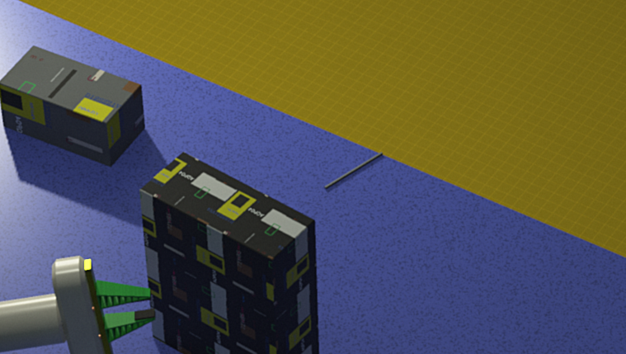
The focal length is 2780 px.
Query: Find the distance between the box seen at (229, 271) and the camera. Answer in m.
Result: 2.64 metres
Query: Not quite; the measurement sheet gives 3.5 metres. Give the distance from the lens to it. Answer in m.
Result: 3.5 metres
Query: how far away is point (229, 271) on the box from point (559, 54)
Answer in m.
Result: 2.38 metres
